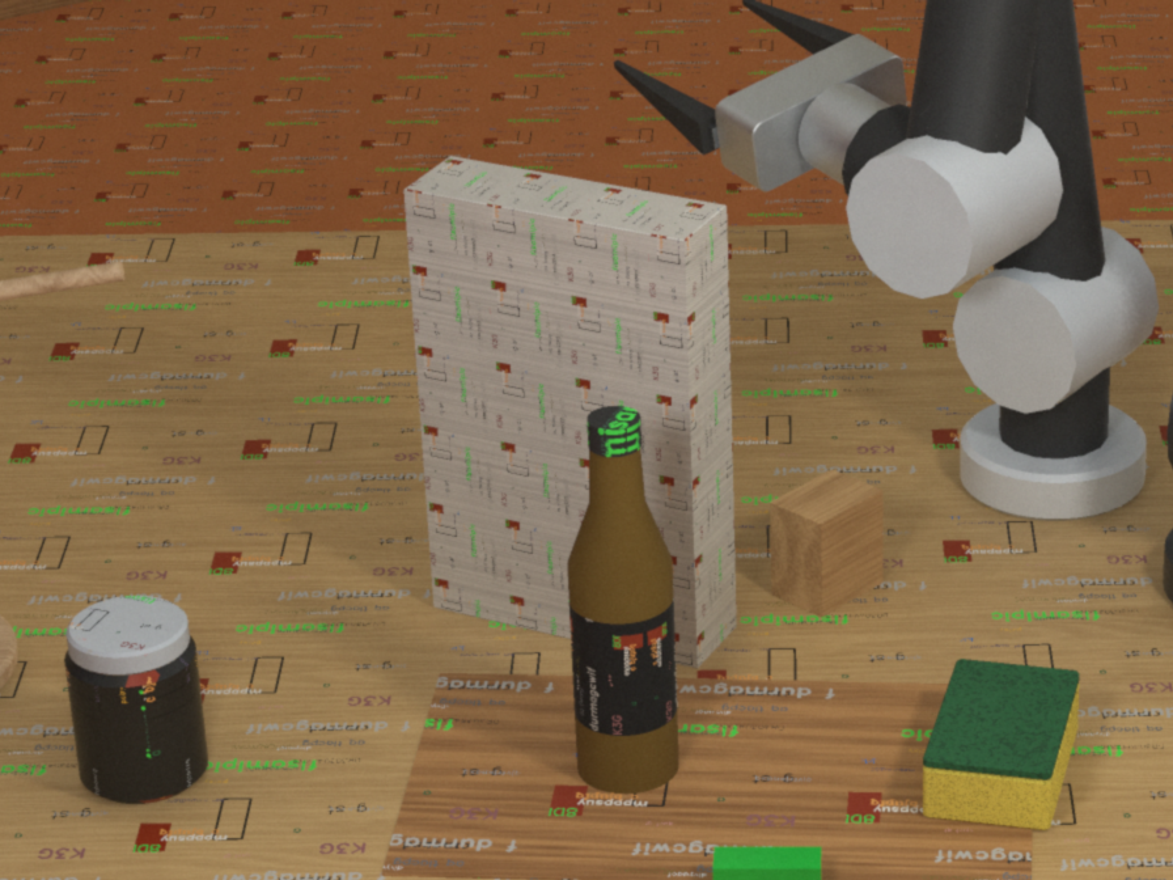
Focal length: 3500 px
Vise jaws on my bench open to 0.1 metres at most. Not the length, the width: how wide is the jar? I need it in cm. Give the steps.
Distance ≈ 201.1 cm
Edges: (71, 708), (200, 691)
Span in pixels = √((200 - 71)² + (708 - 691)²) = 130 px
True span = distance × span in pixels / focal length = 201.1 × 130 / 3500 = 7.5 cm
